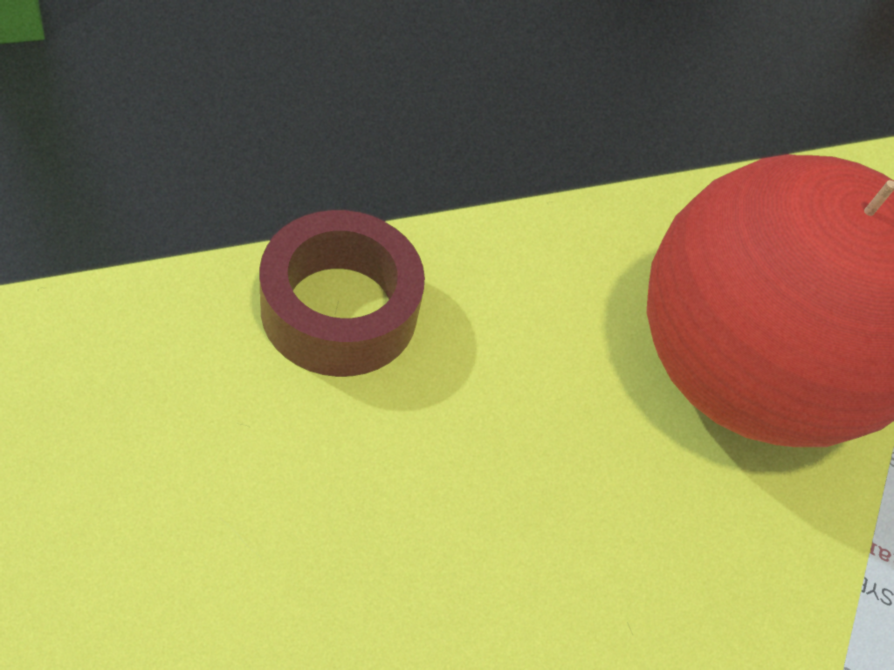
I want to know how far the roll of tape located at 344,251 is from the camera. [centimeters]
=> Approximately 27.6 cm.
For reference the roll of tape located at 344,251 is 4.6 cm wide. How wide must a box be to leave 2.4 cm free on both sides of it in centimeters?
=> That would be 9.4 cm.
